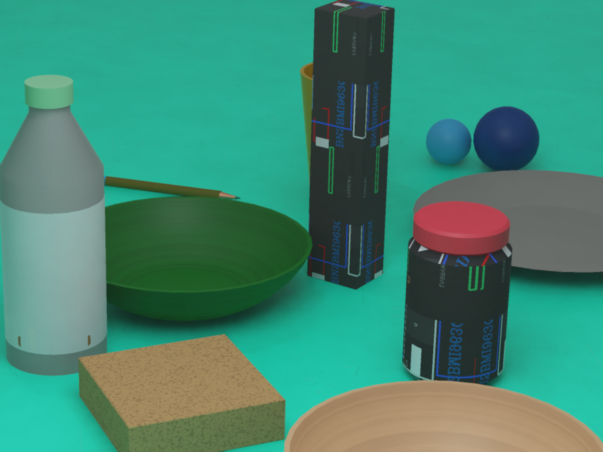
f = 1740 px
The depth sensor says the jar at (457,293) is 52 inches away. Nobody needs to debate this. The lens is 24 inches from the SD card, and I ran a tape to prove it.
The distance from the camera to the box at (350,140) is 59 inches.
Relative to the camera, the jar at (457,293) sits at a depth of 52 inches.
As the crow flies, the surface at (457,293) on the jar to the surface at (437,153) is 21 inches.
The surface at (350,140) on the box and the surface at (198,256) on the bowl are 7 inches apart.
